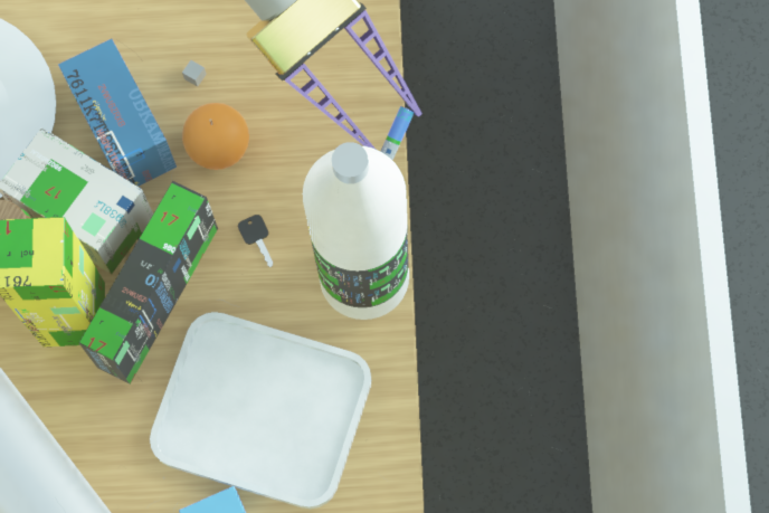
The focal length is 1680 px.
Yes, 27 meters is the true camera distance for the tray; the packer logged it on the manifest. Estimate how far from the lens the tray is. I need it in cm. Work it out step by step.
27 meters can't be right, so I'll go by the picture.
Actual size ≈ 18.5 cm
Opposite edges: (169, 381), (352, 438)
Size in pixels = √((352 - 169)² + (438 - 381)²) = 192 px
Distance = focal length · actual size / size in pixels = 1680 · 18.5 / 192 = 161.9 cm
